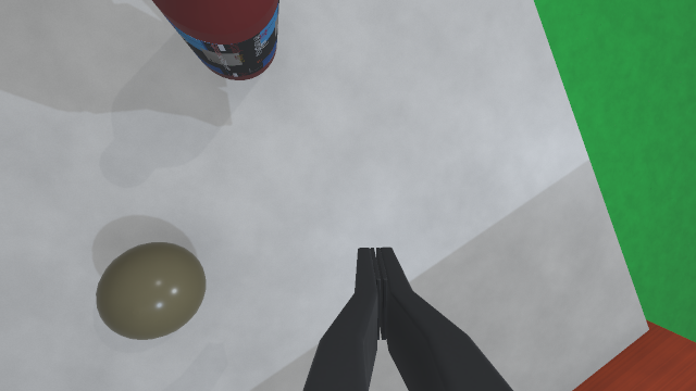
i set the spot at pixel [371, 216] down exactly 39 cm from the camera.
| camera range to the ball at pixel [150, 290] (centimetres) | 26 |
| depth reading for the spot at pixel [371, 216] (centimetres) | 39 |
